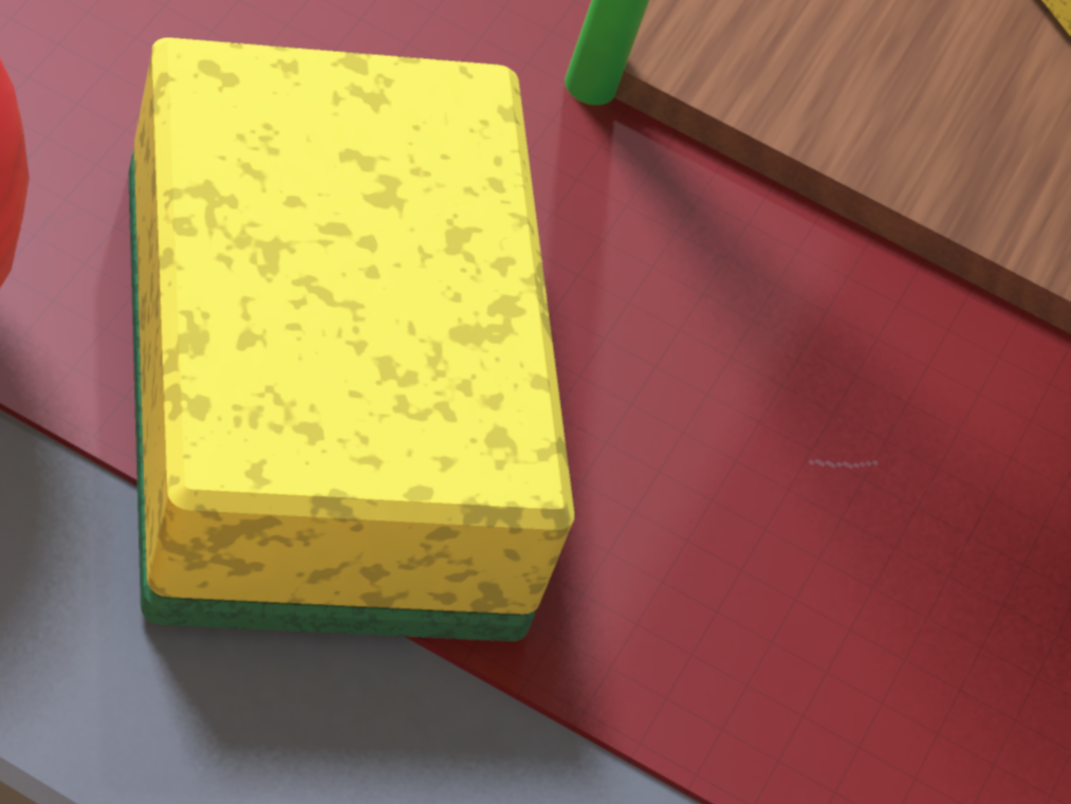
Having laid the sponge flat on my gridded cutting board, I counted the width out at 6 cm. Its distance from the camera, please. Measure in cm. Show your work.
Actual size ≈ 6.0 cm (as stated)
Edges: (134, 345), (550, 333)
Apparent size = √((550 − 134)² + (345 − 333)²) = 416 px
Focal length ≈ 3190 px
Distance = focal length × actual size / apparent size = 3190 × 6.0 / 416 = 46.0 cm
